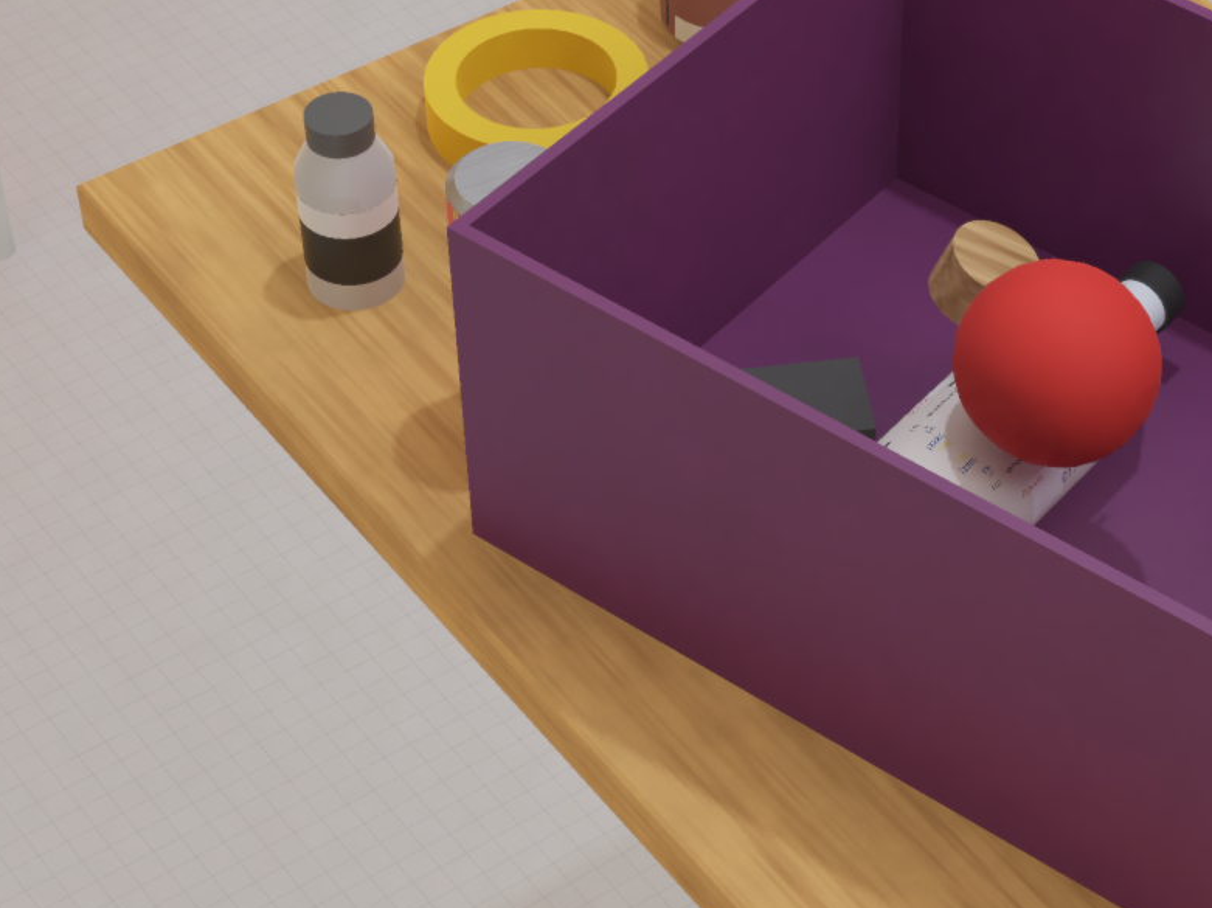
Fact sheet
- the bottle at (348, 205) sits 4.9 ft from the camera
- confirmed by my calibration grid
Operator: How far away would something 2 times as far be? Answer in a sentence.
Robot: That comes to 9.8 ft.
